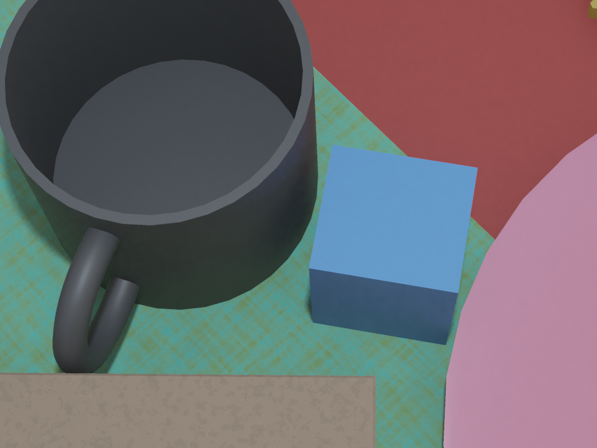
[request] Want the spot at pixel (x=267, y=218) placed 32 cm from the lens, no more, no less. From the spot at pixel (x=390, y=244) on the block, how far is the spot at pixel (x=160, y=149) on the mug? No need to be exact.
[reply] That's roughly 10 cm.
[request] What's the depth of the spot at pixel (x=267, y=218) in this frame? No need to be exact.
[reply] Looks like 44 cm.
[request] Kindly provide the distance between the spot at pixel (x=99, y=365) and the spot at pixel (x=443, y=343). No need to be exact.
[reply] Estimated: 11 cm.
